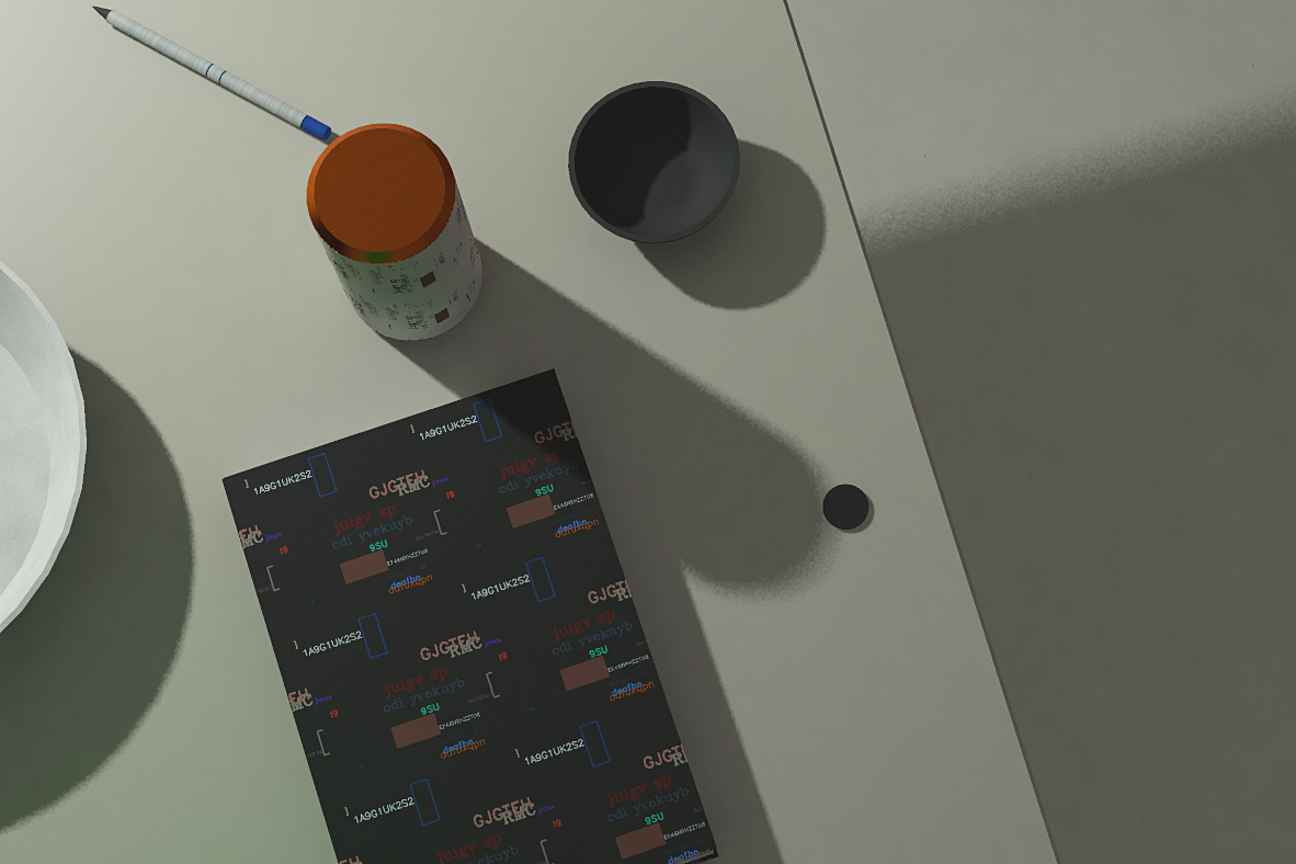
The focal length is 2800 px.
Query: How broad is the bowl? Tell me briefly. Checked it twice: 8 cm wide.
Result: 8 cm
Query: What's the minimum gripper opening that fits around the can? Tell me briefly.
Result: 6 cm
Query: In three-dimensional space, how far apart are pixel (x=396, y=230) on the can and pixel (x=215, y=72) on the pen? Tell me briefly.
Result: Straight line: 20 cm.
